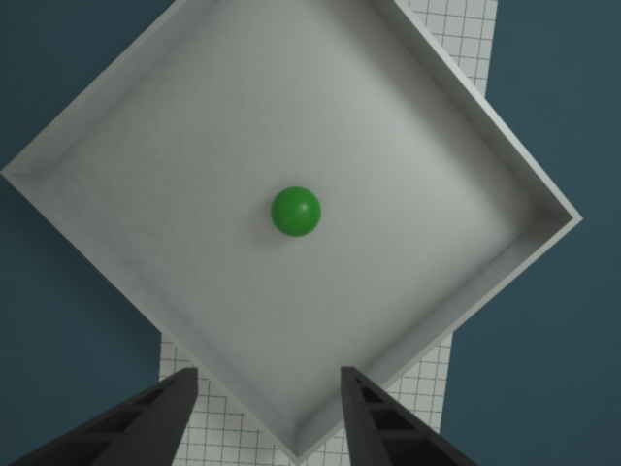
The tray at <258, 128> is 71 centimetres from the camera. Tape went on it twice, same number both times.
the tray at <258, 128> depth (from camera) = 71 centimetres.
